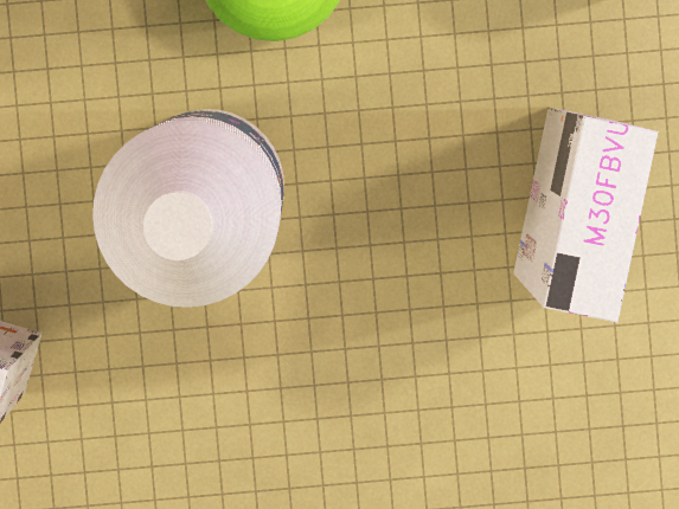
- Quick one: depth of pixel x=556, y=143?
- About 1340 mm.
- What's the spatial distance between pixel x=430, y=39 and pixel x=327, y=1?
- About 85 mm.
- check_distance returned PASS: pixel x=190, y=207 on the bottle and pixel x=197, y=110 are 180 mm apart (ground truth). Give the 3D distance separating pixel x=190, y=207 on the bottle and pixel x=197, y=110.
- 180 mm.
